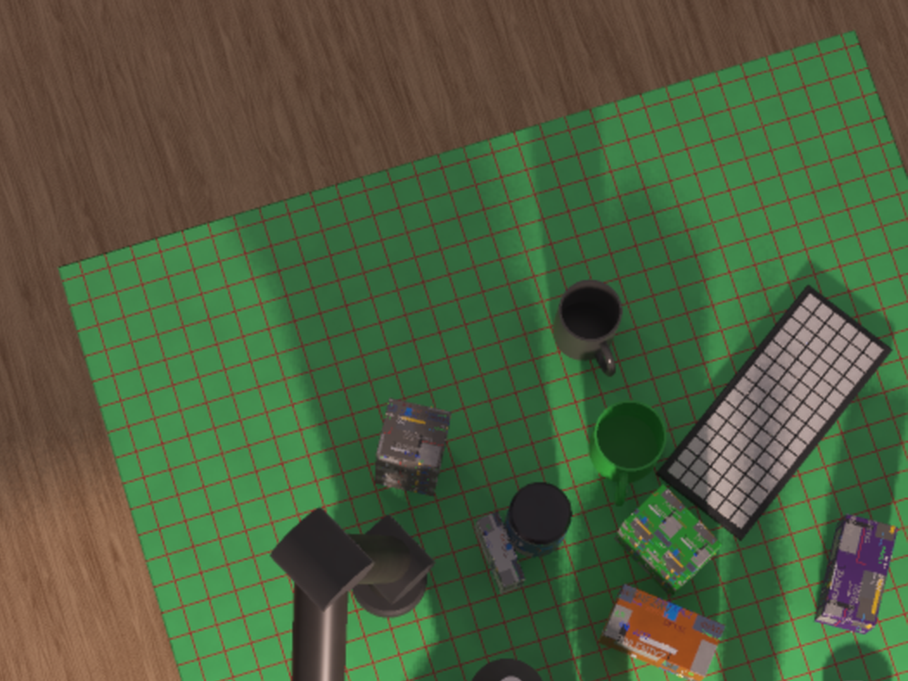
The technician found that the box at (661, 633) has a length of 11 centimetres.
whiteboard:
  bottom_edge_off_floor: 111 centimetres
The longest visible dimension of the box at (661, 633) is 11 centimetres.
